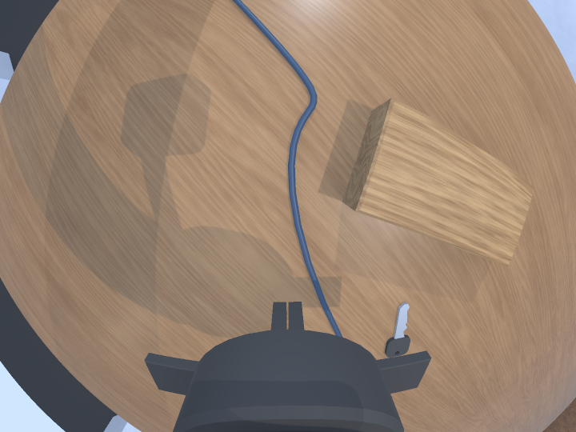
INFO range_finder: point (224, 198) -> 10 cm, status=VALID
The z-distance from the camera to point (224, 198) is 10 cm.
